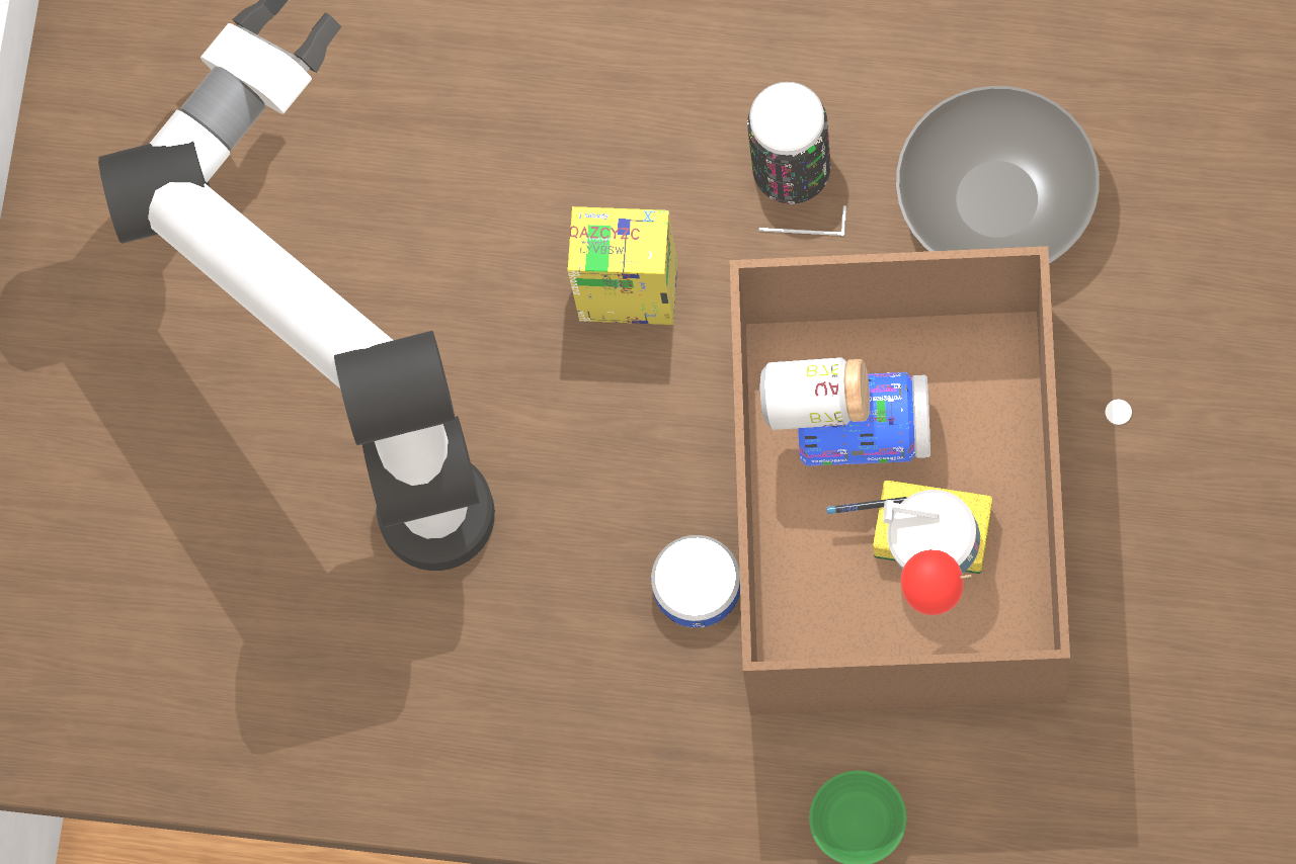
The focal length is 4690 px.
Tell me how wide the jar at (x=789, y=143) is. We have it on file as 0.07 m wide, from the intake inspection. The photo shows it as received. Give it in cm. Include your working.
Real span ≈ 7.0 cm (from the question)
There's nothing to calculate: the width is 7.0 cm.
